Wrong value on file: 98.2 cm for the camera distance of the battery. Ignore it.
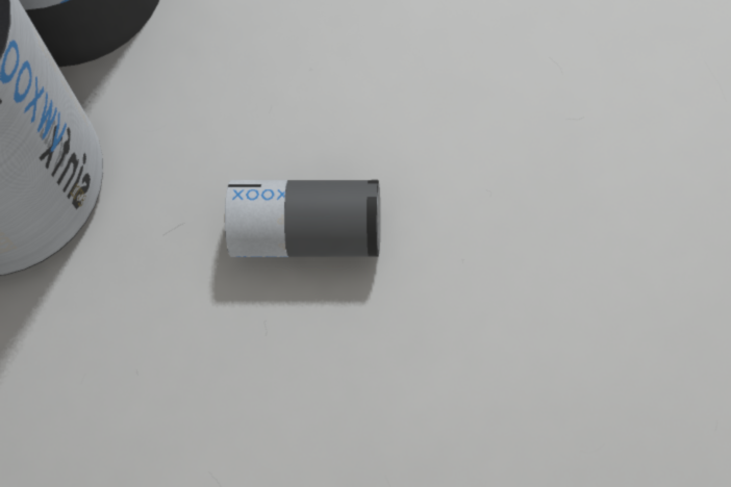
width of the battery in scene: 2.5 cm
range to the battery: 39.9 cm
